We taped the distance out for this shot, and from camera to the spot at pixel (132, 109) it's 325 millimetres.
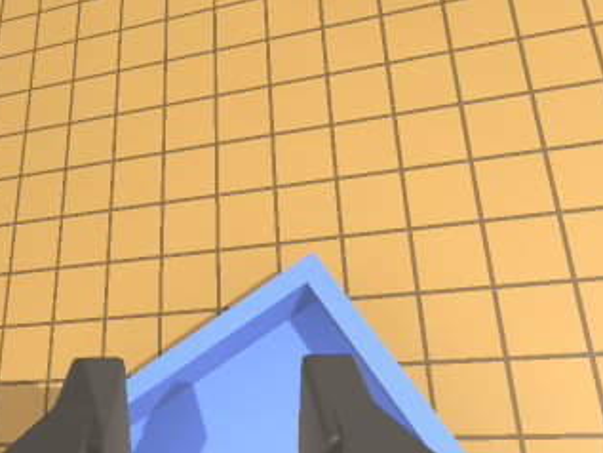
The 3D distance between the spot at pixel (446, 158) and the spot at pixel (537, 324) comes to 82 millimetres.
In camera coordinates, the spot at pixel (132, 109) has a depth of 325 millimetres.
